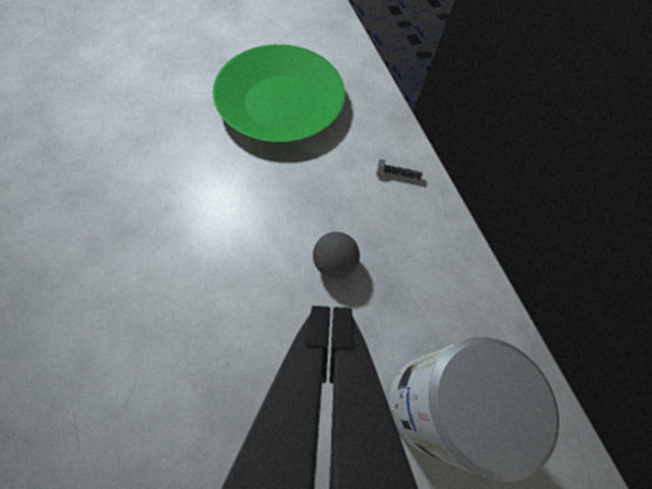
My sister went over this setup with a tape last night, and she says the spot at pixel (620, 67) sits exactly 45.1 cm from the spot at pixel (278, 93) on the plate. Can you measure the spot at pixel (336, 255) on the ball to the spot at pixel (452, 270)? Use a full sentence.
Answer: Measured in 3D, the distance from the spot at pixel (336, 255) on the ball to the spot at pixel (452, 270) is 11.1 cm.
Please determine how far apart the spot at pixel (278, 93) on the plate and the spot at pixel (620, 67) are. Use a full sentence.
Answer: The vector from the spot at pixel (278, 93) on the plate to the spot at pixel (620, 67) has a length of 45.1 cm.
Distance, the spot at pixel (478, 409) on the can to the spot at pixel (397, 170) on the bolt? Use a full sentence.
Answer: Between the spot at pixel (478, 409) on the can and the spot at pixel (397, 170) on the bolt, the distance is 22.2 cm.
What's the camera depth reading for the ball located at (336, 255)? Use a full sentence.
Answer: Along the camera's viewing axis, the ball located at (336, 255) is 27.1 cm out.
